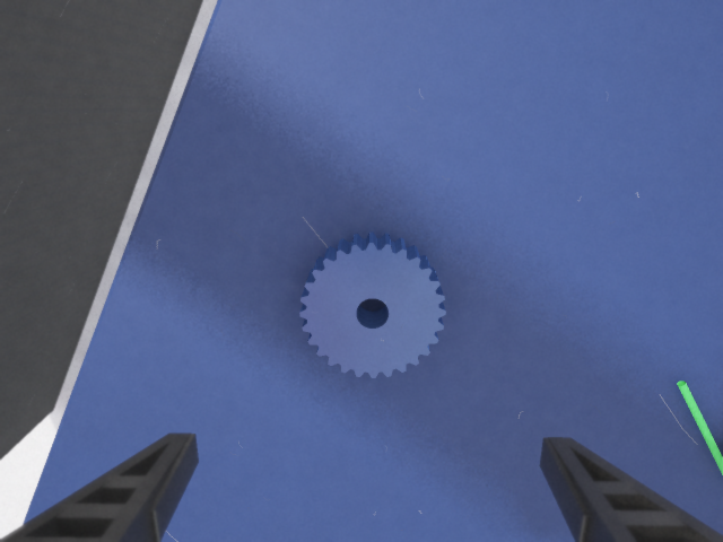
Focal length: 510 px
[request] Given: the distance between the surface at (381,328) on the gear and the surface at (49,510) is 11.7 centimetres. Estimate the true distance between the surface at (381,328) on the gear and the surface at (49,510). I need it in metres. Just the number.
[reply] 0.117
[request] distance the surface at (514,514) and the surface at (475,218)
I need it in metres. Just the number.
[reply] 0.135
